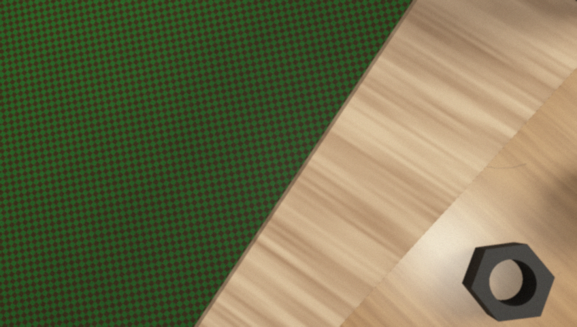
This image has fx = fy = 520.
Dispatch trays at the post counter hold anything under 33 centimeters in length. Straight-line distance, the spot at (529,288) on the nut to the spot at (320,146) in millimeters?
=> 118 mm
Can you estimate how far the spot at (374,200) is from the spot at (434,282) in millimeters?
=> 48 mm
